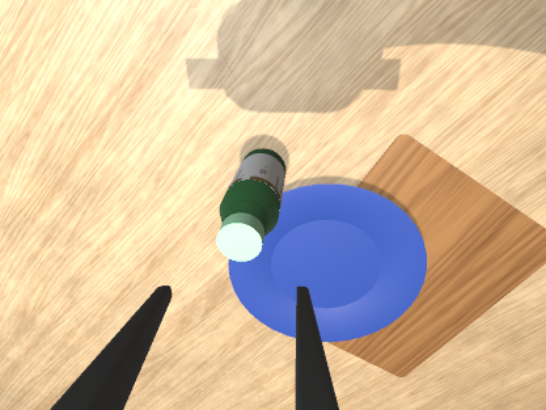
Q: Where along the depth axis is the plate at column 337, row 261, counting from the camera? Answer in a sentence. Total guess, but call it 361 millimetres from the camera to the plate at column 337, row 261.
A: The plate at column 337, row 261 sits about 363 millimetres away.
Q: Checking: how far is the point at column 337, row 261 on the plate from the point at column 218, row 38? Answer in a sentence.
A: I'd say 254 millimetres.
